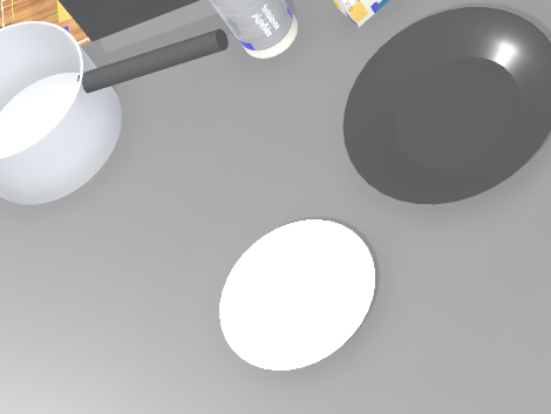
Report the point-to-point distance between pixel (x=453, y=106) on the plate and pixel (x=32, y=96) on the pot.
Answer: 1.6 feet
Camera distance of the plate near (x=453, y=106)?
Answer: 7.1 feet
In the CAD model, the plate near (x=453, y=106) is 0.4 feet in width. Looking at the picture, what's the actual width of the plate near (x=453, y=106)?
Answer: 0.4 feet
